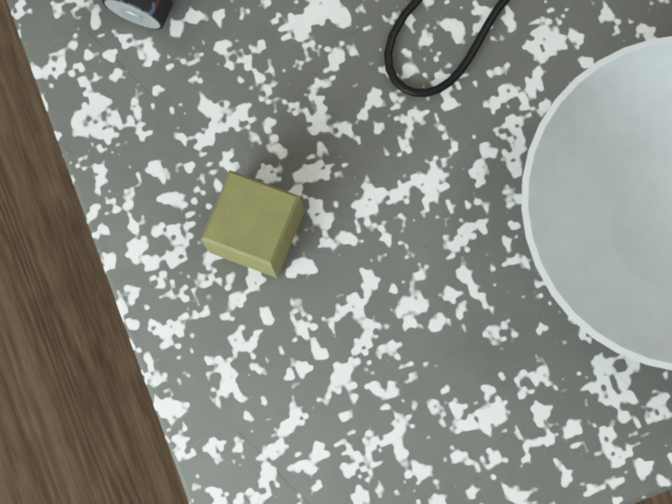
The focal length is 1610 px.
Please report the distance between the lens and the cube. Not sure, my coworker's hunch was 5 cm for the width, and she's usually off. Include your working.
True span ≈ 4.2 cm
Endpoints: (214, 208), (292, 239)
Span in pixels = √((292 - 214)² + (239 - 208)²) = 84 px
Depth = focal length · true span / span in pixels = 1610 · 4.2 / 84 = 80.5 cm
